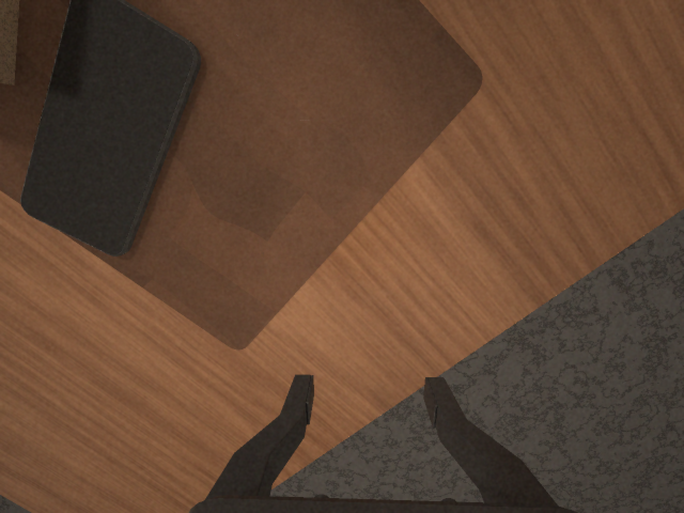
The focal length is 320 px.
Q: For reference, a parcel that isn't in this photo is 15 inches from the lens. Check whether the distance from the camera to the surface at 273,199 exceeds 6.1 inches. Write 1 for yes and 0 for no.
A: 1
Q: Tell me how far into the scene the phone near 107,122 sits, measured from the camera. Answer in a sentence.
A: The phone near 107,122 sits about 7.7 inches away.
